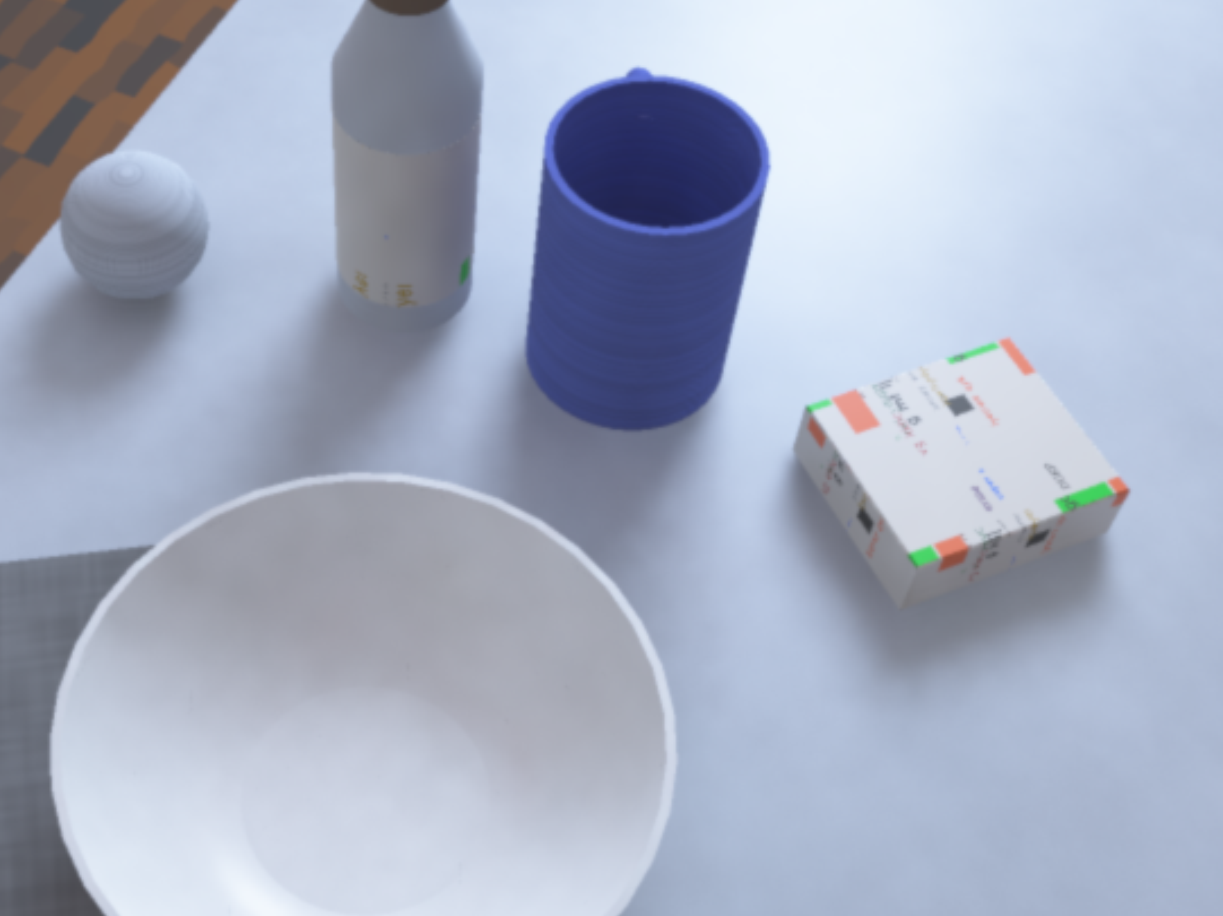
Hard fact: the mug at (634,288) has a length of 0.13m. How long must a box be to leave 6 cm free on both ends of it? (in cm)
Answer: 25 cm.
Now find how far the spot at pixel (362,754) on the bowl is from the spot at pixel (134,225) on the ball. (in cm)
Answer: ~21.9 cm.
